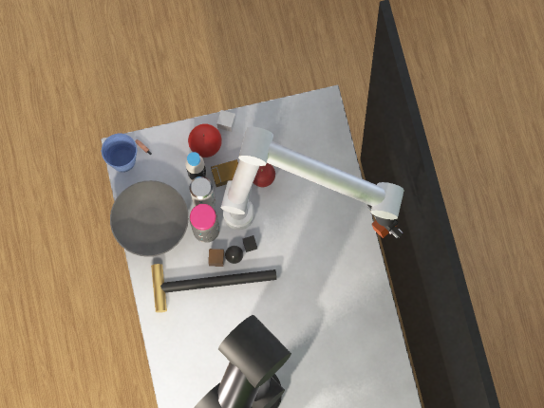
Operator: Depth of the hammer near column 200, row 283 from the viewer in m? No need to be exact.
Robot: 3.4
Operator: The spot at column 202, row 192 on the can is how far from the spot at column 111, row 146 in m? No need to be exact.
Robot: 0.3
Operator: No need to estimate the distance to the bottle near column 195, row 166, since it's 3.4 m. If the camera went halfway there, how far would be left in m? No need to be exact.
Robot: 1.7
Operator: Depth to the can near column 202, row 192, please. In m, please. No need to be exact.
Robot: 3.4
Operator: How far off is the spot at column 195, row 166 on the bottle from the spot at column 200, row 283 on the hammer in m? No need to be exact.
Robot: 0.3
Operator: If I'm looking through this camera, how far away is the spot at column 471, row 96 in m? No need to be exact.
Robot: 4.3
